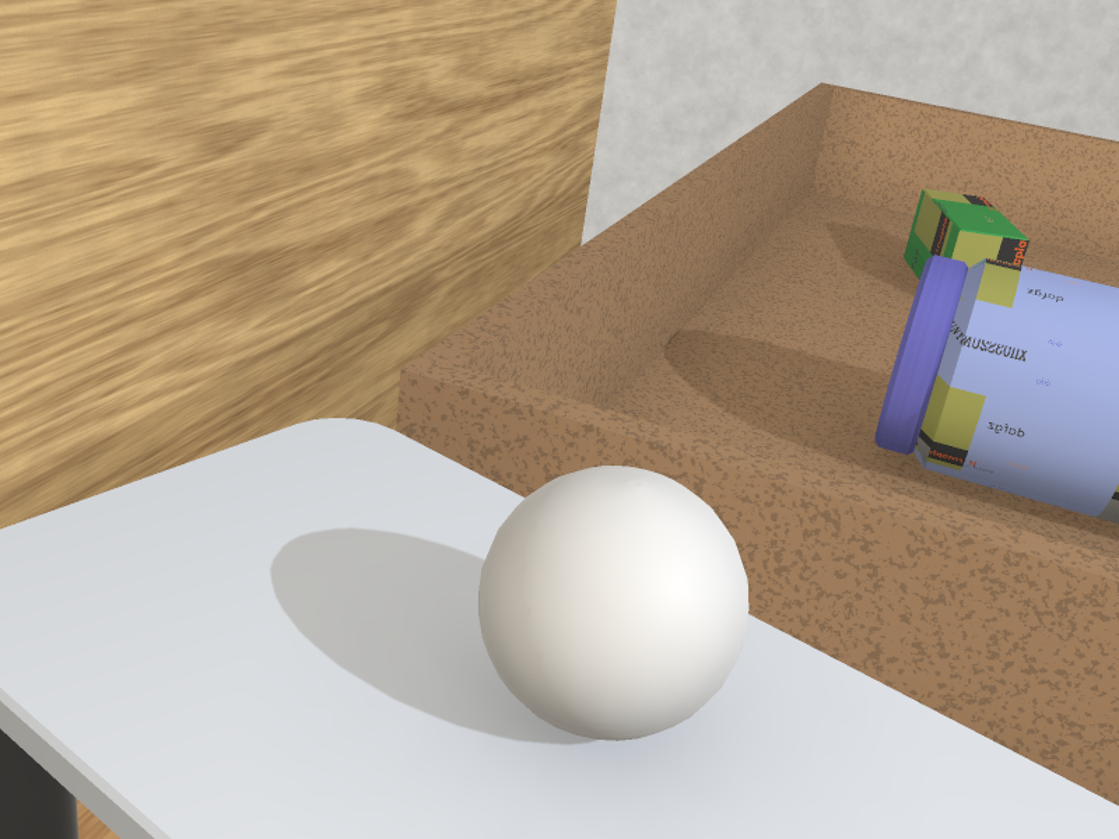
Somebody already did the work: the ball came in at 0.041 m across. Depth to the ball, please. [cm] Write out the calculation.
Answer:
Real span = 4.1 cm (your figure)
Endpoints: (479, 603), (747, 603)
Apparent span = 747 - 479 = 268 px
Focal length ≈ 1190 px
Depth = focal length · real span / apparent span = 1190 · 4.1 / 268 = 18.2 cm
